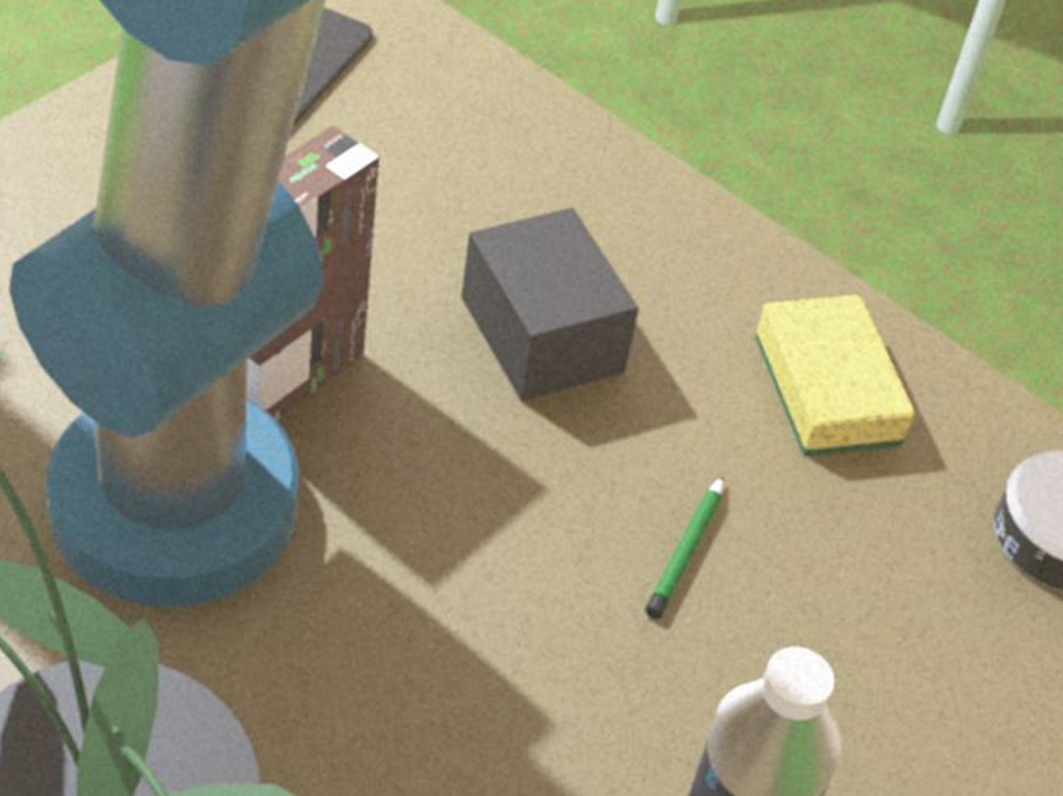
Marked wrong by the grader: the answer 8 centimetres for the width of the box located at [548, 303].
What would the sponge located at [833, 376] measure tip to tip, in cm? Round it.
10 centimetres
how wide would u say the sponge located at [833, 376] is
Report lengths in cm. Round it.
7 centimetres
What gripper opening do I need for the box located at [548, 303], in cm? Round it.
9 centimetres
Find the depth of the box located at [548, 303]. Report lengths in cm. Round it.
120 centimetres
